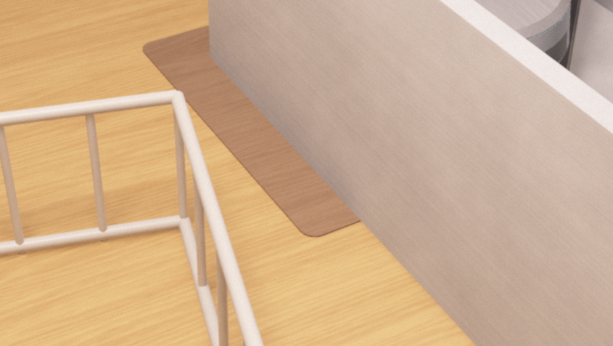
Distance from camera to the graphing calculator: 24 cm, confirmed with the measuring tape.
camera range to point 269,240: 64 cm
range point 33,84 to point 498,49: 38 cm
